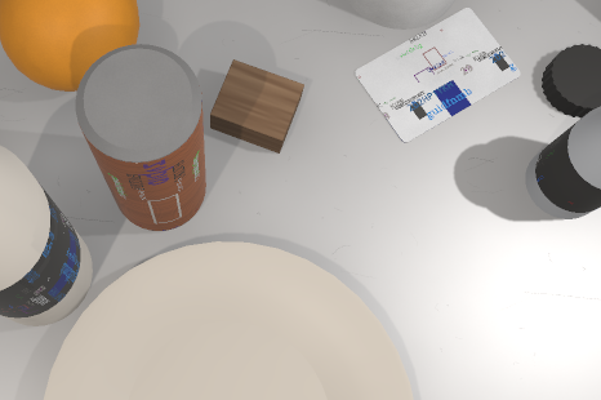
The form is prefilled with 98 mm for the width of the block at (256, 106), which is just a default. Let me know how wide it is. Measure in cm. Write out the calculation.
Distance ≈ 43.5 cm
Edges: (219, 92), (292, 119)
Span in pixels = √((292 − 219)² + (119 − 92)²) = 78 px
Focal length ≈ 770 px
Actual span = distance × span in pixels / focal length = 43.5 × 78 / 770 = 4.4 cm
